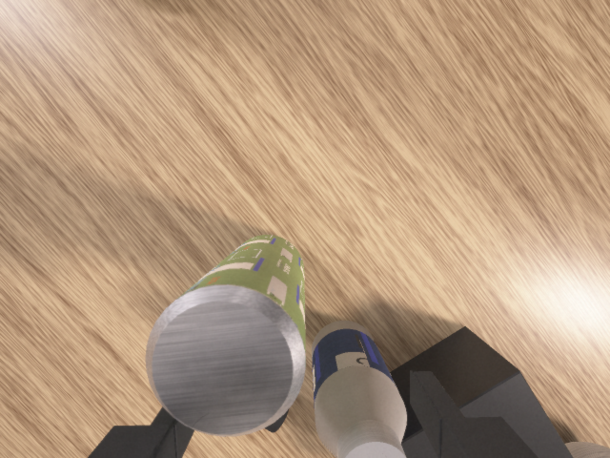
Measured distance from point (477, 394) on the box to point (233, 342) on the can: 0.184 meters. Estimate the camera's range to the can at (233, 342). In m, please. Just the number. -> 0.118
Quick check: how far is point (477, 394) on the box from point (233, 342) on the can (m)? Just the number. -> 0.184
